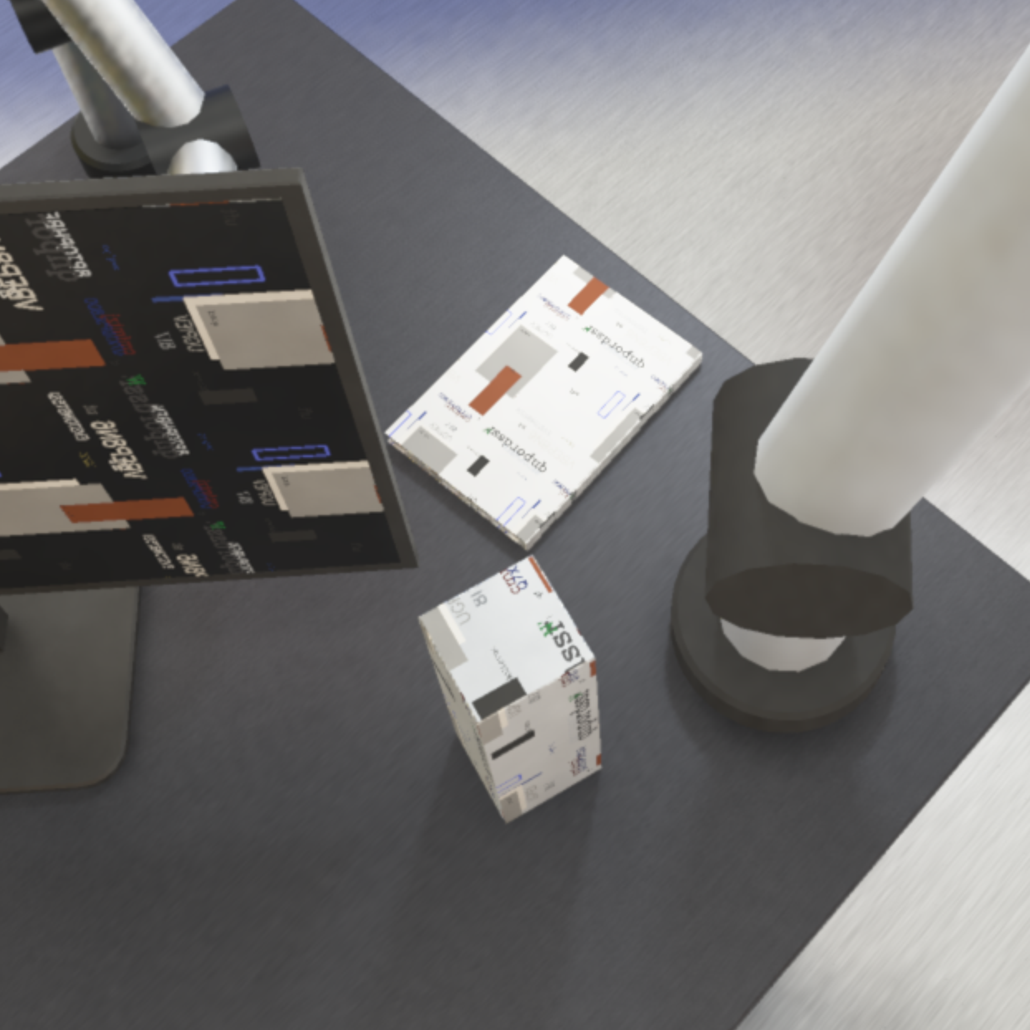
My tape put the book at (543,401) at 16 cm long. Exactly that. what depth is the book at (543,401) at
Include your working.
Actual size = 16.0 cm (given)
Endpoints: (455, 492), (629, 303)
Size in the image = sqrt((629 - 455)^2 + (492 - 303)^2) = 257 px
Focal length: about 1590 px
Distance = focal length * actual size / size in the image = 1590 * 16.0 / 257 = 99.0 cm
